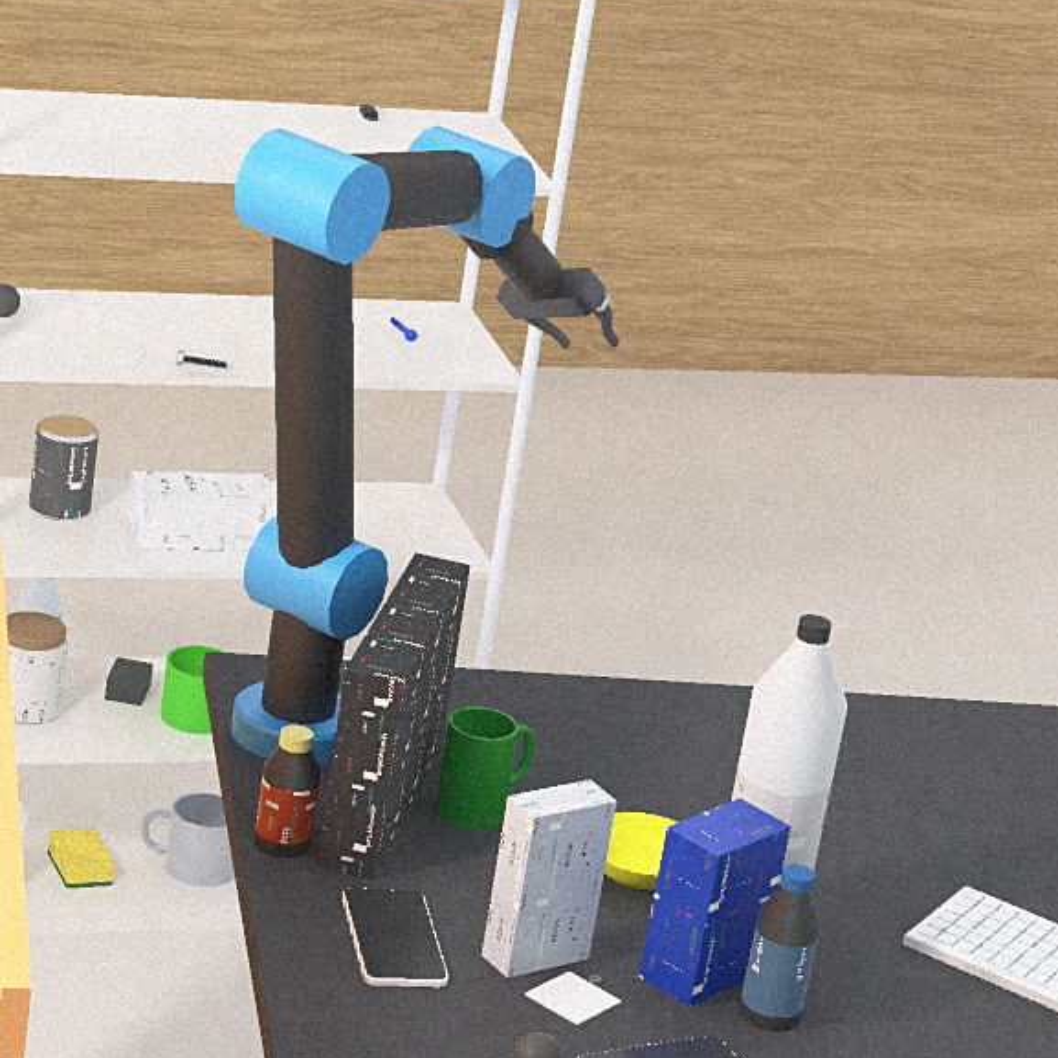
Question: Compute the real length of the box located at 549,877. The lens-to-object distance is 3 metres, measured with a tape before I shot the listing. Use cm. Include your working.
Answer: Distance from the camera = 300.0 cm (your figure)
Edge pixels: (533, 971), (564, 785)
Apparent size = √((564 - 533)² + (971 - 785)²) = 189 px
Focal length ≈ 3810 px
Physical size = distance from the camera · apparent size / focal length = 300.0 · 189 / 3810 = 14.9 cm
